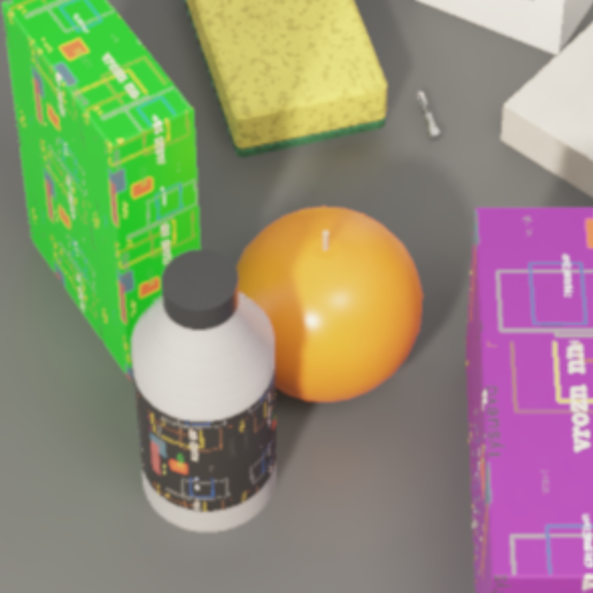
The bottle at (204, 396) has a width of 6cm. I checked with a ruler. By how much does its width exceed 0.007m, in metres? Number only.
0.053
